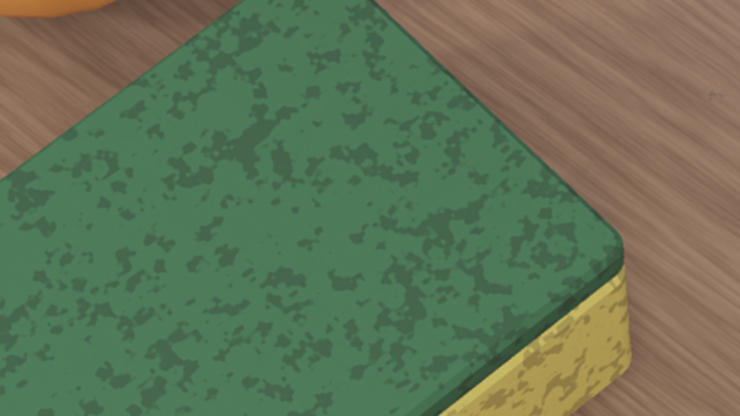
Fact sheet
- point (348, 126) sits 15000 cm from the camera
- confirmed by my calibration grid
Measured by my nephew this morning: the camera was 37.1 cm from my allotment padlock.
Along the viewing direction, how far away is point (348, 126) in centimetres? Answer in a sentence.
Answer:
About 58.9 cm, going by the photo. Is 15000 cm a typo?
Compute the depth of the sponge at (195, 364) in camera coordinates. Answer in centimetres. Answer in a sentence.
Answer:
It's about 57.2 cm away.
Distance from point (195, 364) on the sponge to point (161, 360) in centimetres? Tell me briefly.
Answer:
Around 0.5 cm, point to point.
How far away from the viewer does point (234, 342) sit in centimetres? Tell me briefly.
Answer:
Estimated at 57.3 cm.
